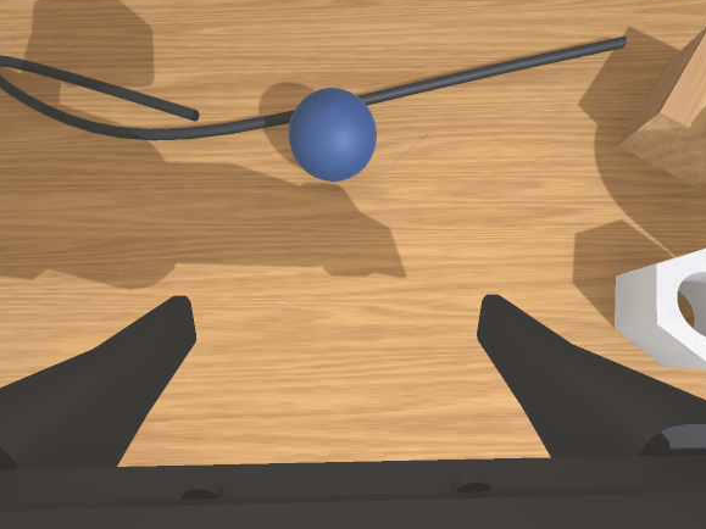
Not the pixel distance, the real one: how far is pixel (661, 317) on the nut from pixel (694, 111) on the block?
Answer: approximately 9 centimetres
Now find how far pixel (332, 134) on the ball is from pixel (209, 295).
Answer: approximately 8 centimetres
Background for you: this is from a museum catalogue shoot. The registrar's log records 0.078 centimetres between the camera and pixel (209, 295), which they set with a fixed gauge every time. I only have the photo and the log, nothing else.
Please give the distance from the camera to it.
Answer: It looks closer to 14 centimetres, so I'd double-check that 0.078 centimetres.
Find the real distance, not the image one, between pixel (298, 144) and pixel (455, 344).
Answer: approximately 10 centimetres
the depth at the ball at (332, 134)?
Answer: approximately 12 centimetres
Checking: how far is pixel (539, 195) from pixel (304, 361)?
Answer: approximately 13 centimetres
